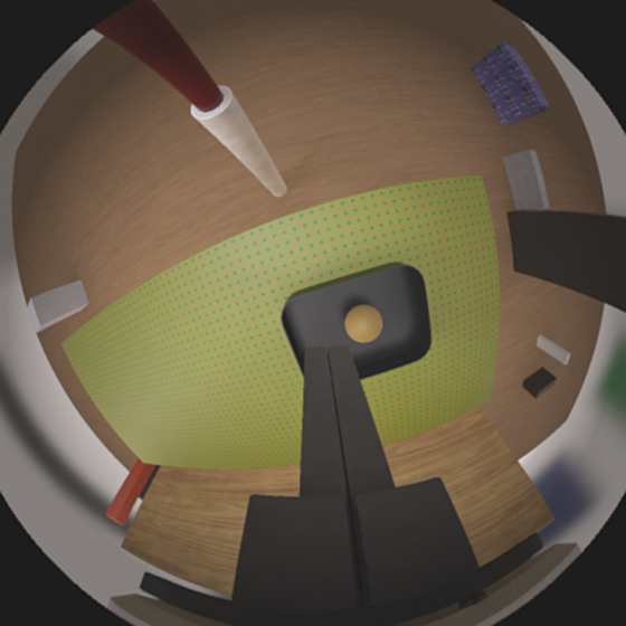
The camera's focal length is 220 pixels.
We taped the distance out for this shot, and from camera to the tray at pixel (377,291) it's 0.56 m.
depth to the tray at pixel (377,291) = 0.56 m.
